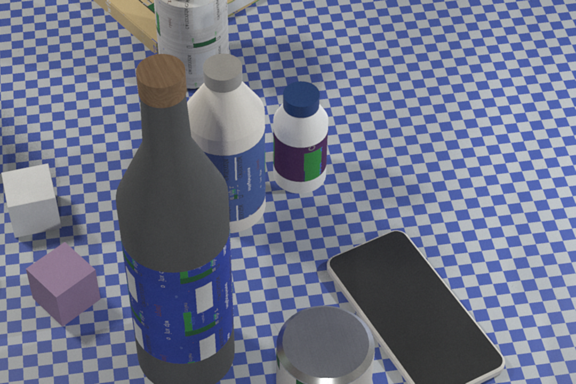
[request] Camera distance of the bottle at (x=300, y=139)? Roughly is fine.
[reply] Its depth is about 106 centimetres.
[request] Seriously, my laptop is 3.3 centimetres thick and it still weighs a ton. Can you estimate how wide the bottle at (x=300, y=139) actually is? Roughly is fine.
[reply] It measures about 4 centimetres.
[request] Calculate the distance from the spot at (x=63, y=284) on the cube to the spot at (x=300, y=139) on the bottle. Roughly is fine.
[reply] My estimate is 23 centimetres.
